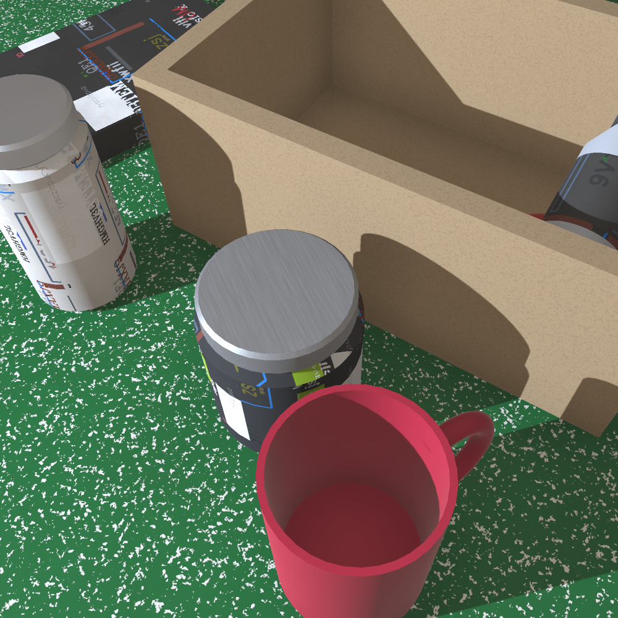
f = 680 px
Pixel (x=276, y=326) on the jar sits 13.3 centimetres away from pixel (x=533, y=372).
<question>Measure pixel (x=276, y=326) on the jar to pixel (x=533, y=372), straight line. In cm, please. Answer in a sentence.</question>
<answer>The direct distance between pixel (x=276, y=326) on the jar and pixel (x=533, y=372) works out to 13.3 centimetres.</answer>
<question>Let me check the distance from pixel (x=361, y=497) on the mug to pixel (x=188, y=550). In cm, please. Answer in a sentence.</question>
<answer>Taking depth into account, pixel (x=361, y=497) on the mug and pixel (x=188, y=550) are 8.1 centimetres apart.</answer>
